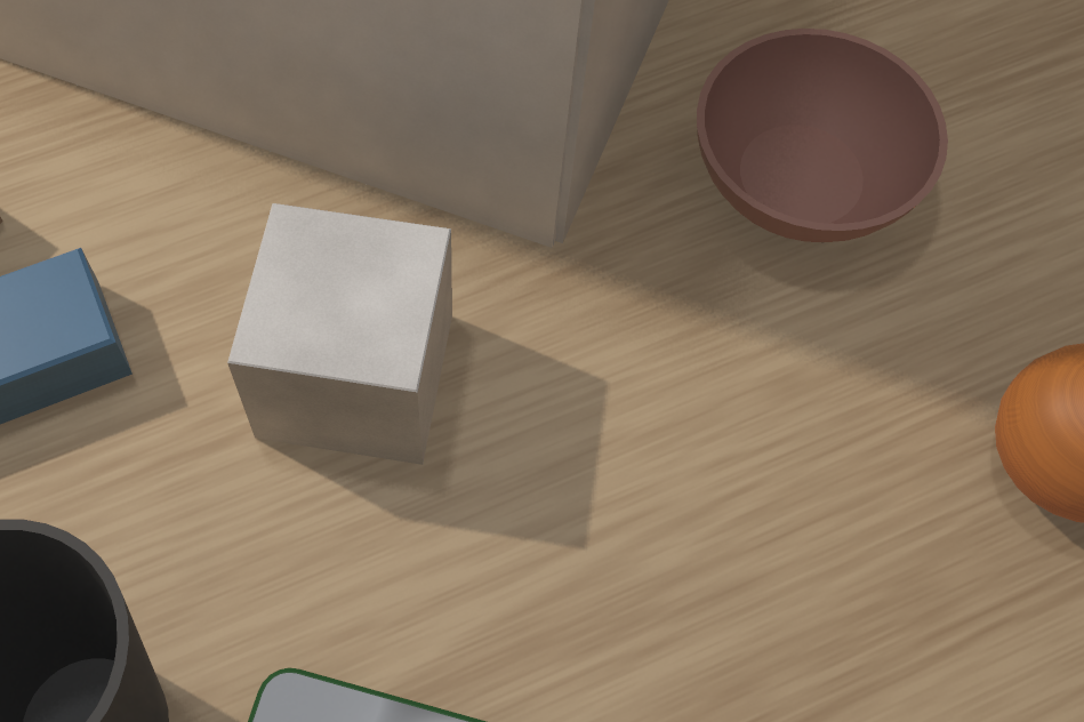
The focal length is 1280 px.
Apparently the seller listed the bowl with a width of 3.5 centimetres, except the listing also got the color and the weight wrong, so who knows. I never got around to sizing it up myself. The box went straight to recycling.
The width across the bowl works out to 9.2 centimetres.
